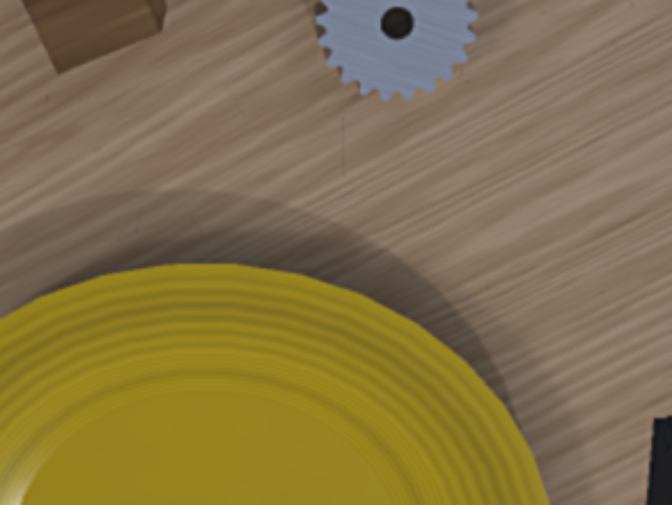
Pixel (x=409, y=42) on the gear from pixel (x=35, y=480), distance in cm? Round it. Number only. 18
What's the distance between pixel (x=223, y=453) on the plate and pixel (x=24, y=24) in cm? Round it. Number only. 15
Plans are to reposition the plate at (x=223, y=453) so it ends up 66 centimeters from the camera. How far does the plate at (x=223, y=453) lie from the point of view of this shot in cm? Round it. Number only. 45
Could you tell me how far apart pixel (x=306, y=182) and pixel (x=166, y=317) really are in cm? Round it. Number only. 6
